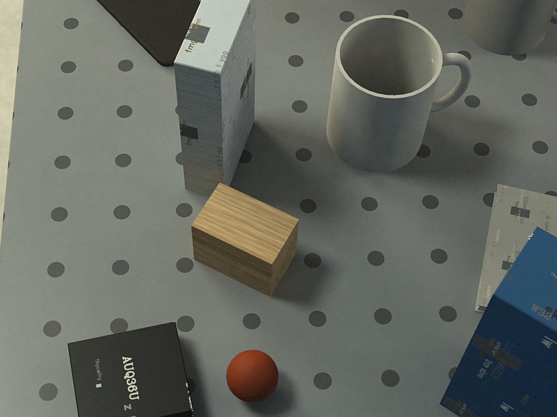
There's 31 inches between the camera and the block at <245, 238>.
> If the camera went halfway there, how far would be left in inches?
15.5 inches
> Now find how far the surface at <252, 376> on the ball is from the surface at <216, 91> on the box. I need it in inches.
approximately 8.3 inches
